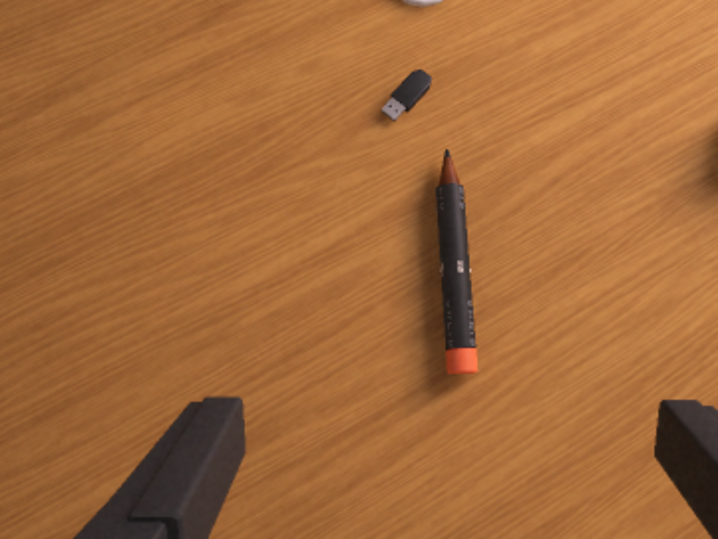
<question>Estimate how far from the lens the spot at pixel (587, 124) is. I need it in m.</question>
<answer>0.392 m.</answer>
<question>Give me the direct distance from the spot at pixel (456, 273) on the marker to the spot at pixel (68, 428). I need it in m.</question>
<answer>0.242 m.</answer>
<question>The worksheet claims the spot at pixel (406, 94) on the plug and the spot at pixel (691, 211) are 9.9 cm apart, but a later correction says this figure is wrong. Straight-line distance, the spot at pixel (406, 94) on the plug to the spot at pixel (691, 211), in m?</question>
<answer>0.205 m.</answer>
